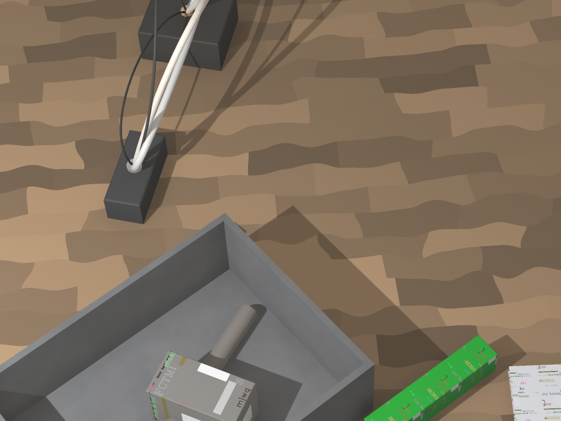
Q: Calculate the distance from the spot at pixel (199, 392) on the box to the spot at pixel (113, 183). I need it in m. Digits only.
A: 0.38
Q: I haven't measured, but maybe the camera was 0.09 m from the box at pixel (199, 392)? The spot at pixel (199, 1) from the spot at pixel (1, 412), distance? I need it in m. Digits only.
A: 0.66
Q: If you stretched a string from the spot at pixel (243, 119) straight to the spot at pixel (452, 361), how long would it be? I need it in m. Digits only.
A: 0.53
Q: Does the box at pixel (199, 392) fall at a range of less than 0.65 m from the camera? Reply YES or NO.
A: NO
